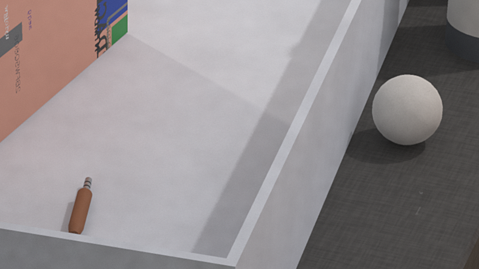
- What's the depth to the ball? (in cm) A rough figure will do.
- The ball sits about 94 cm away.
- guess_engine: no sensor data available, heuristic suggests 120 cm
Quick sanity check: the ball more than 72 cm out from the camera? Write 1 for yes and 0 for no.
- 1
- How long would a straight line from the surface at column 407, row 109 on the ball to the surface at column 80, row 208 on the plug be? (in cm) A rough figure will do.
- Somewhere around 17 cm.
